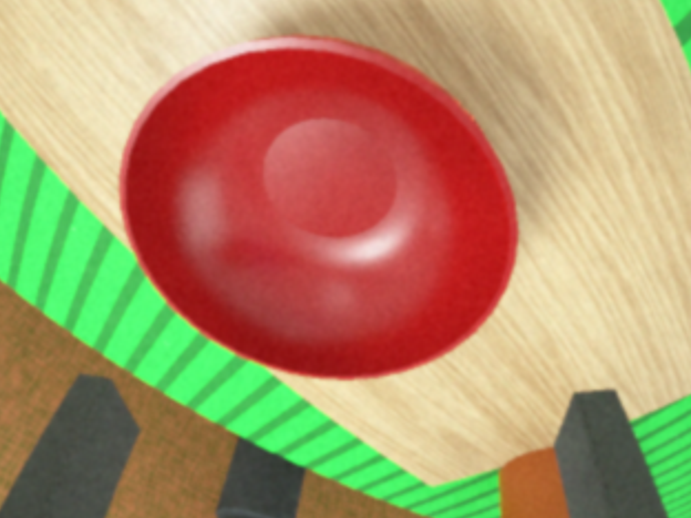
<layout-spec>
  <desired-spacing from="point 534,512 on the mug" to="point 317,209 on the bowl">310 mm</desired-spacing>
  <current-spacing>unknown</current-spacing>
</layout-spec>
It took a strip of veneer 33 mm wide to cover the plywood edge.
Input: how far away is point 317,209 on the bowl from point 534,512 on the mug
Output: As the crow flies, point 534,512 on the mug to point 317,209 on the bowl is 272 mm.
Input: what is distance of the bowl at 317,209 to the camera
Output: The distance from the camera to the bowl at 317,209 is 236 mm.
